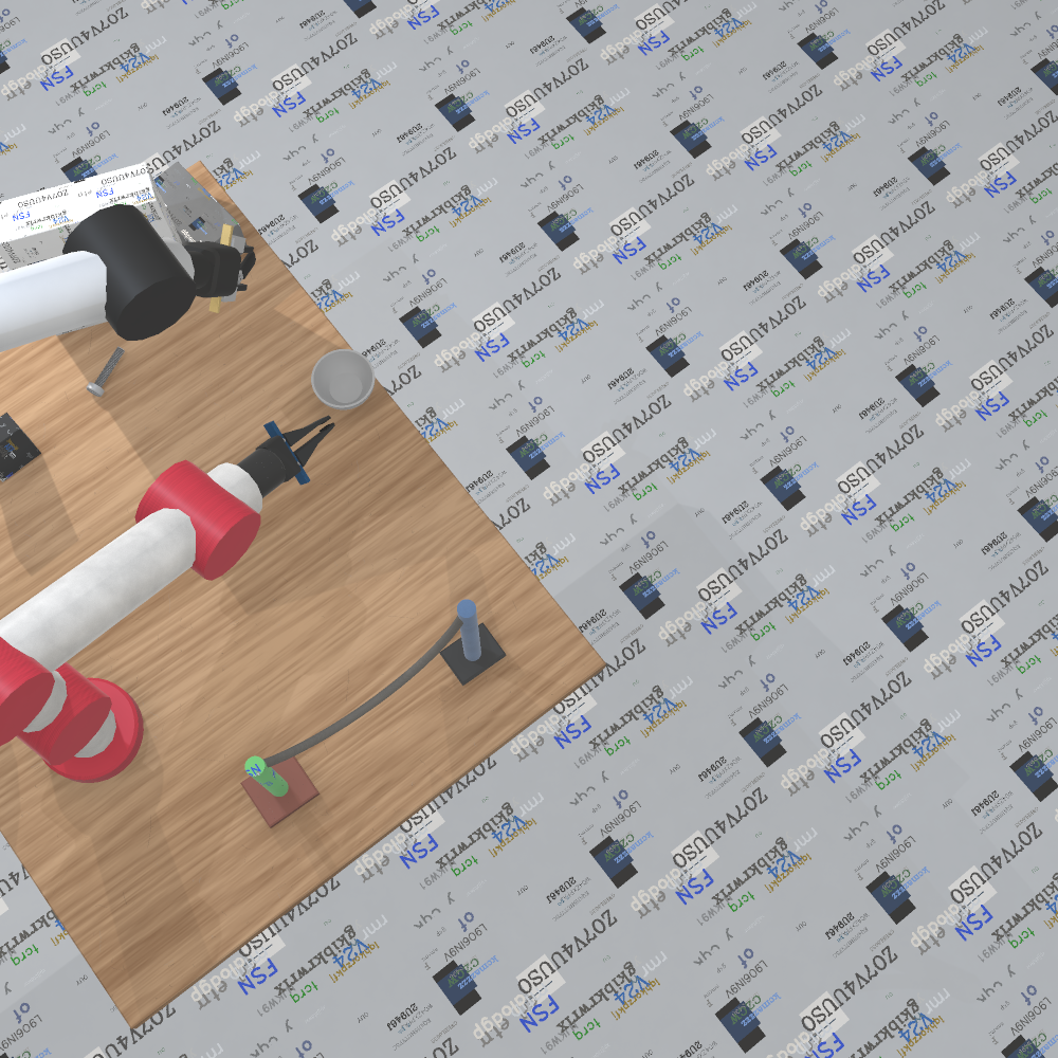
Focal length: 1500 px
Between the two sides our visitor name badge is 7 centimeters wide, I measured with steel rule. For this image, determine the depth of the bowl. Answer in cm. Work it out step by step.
Actual size ≈ 8.3 cm
Edges: (311, 379), (374, 379)
Size in the image = 374 - 311 = 63 px
Depth = focal length × actual size / size in the image = 1500 × 8.3 / 63 = 197.6 cm
